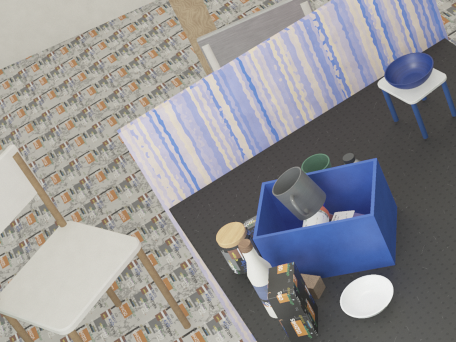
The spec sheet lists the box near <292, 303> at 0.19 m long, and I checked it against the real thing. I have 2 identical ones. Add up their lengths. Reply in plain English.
That would be 0.38 m.
